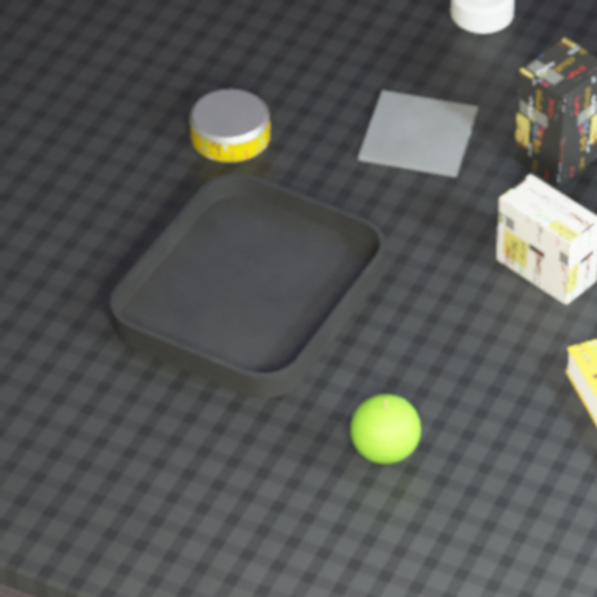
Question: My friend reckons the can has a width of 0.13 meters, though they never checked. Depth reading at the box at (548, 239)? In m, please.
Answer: 2.69

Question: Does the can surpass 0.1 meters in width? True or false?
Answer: false

